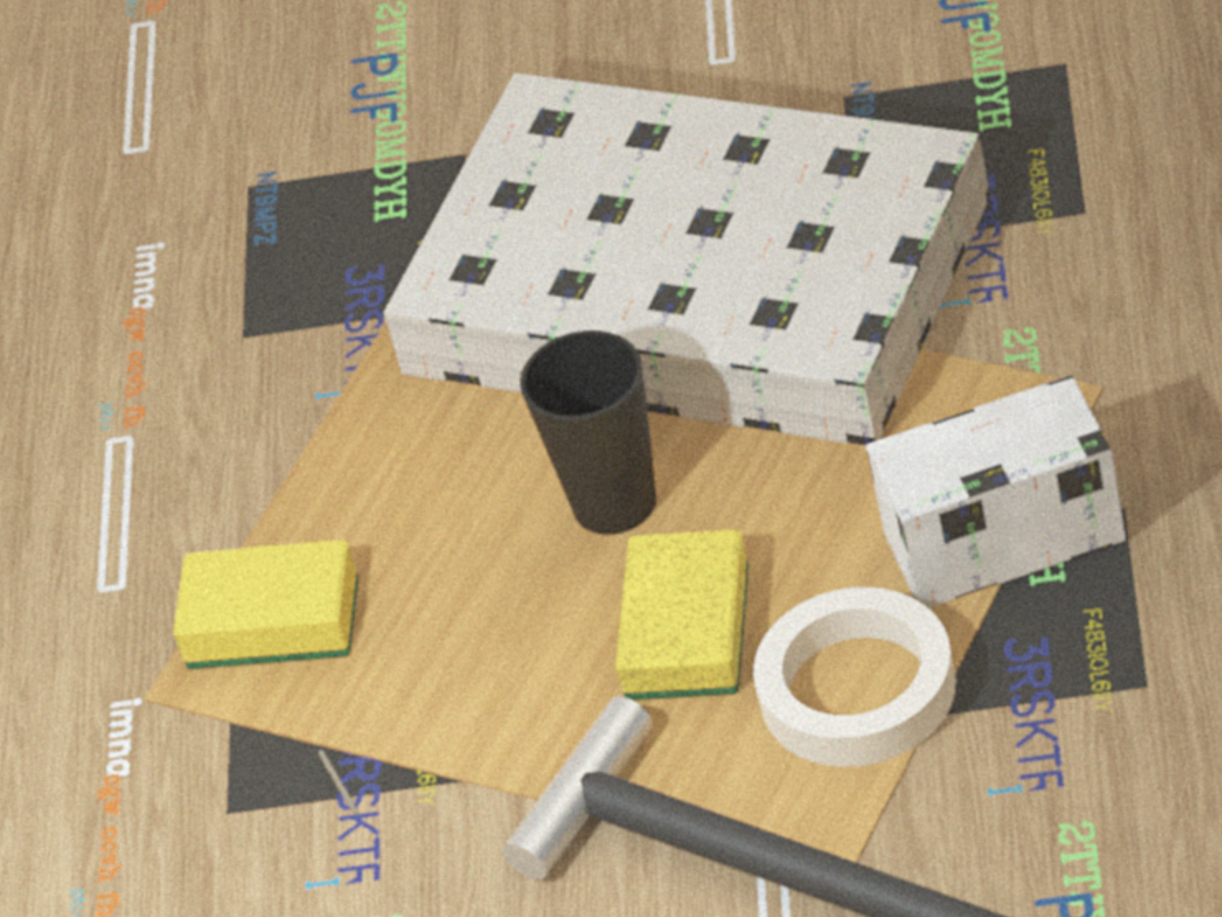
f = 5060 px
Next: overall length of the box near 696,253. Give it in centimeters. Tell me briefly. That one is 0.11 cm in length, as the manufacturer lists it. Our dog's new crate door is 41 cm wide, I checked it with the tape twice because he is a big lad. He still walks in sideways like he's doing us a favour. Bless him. 0.11 cm can't be right. It looks like about 30 cm.
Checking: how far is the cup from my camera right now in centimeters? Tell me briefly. The depth is 276 cm.
